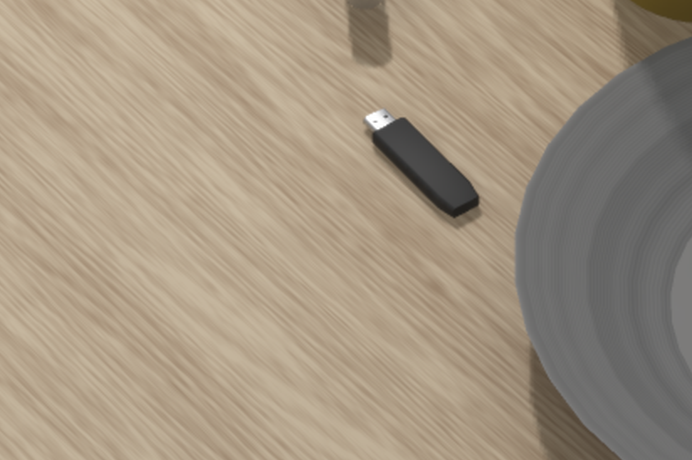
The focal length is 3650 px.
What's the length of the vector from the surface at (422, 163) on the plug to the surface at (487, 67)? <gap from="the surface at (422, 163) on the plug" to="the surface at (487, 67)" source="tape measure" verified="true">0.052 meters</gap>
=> Based on your figure, 0.052 meters.
